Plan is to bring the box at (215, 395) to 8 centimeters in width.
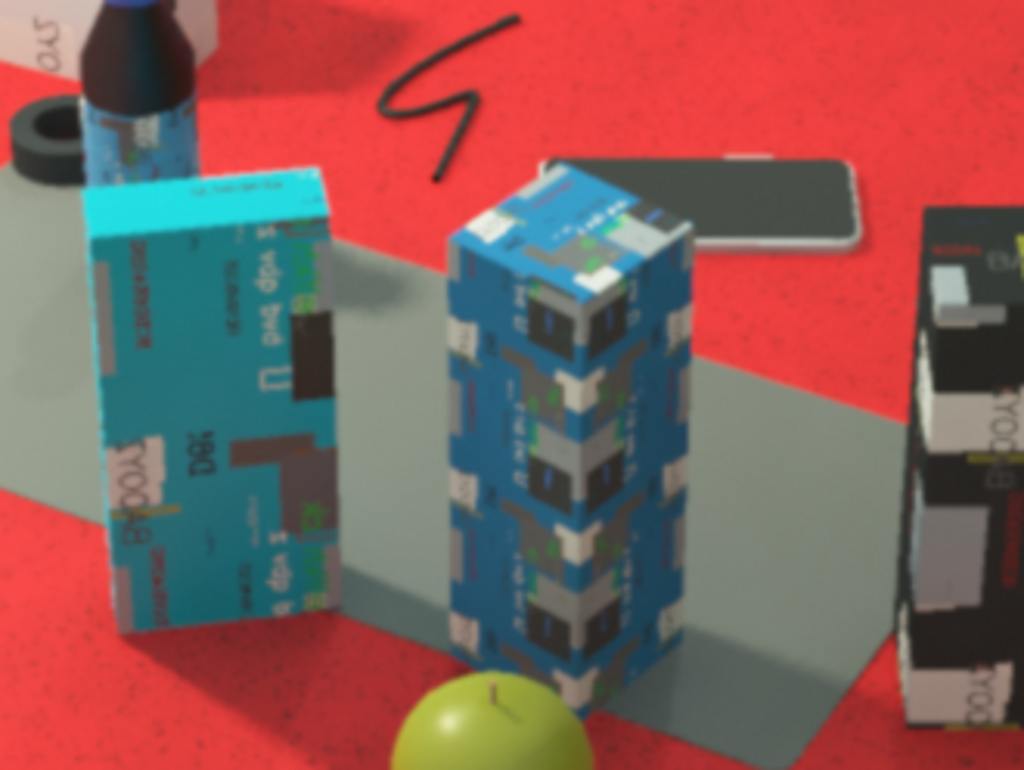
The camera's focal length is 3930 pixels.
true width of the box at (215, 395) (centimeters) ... 9
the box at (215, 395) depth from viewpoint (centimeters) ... 157
